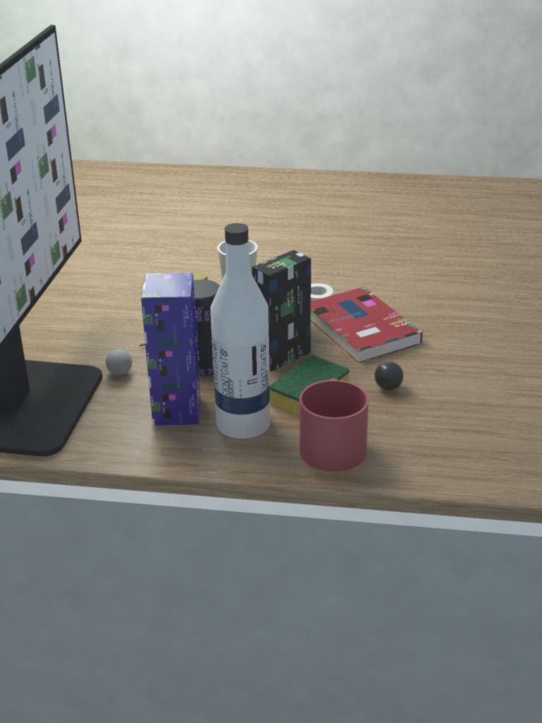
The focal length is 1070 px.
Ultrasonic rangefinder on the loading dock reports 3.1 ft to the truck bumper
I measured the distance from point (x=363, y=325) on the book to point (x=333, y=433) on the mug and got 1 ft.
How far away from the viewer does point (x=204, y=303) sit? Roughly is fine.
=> 4 ft
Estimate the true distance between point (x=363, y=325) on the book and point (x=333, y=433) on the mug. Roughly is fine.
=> 1 ft
